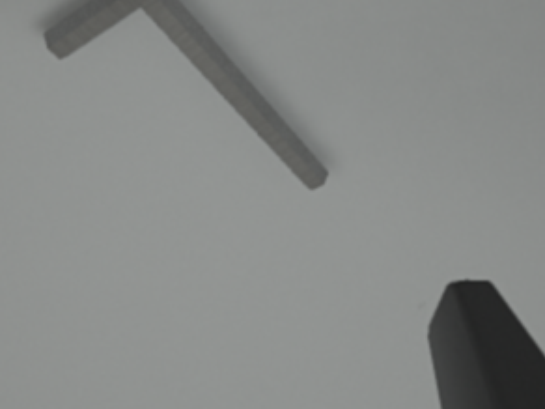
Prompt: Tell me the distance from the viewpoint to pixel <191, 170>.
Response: approximately 21 cm

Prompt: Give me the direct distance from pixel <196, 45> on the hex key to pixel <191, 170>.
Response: approximately 5 cm

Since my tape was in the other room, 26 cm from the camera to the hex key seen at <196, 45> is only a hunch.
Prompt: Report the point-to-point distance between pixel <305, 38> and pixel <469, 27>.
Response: approximately 3.9 cm

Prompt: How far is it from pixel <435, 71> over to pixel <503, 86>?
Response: approximately 1.9 cm

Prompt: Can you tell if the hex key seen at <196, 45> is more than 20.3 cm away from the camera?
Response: no

